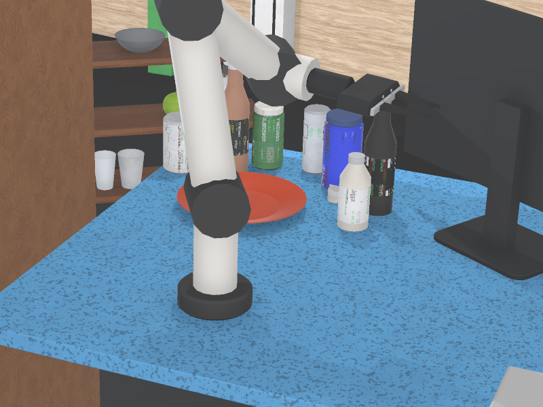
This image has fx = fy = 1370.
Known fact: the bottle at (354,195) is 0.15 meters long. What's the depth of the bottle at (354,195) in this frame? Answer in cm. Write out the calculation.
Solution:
True size = 15.0 cm, as given
Edge pixels: (352, 231), (356, 151)
Apparent size = √((356 - 352)² + (231 - 151)²) = 80 px
Depth = focal length × true size / apparent size = 1370 × 15.0 / 80 = 256.9 cm
